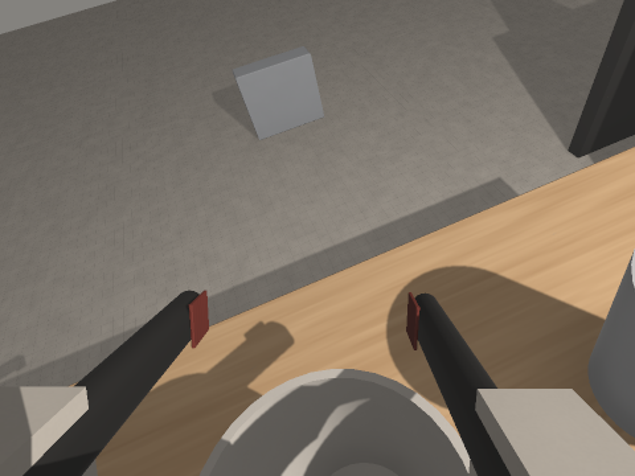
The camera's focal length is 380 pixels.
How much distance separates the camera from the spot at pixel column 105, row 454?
211 millimetres
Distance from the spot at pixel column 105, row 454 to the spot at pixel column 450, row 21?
2558 millimetres
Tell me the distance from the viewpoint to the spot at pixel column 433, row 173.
1416 millimetres
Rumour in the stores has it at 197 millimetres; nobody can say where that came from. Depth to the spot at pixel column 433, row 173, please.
1416 millimetres
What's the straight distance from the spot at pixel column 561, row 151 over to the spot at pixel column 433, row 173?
482 millimetres
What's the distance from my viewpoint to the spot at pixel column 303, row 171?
1577 millimetres
